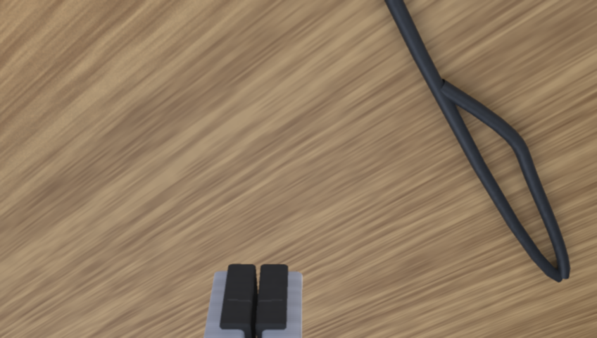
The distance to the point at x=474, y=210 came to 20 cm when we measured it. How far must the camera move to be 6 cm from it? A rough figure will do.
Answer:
14 cm
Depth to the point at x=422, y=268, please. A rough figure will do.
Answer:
22 cm
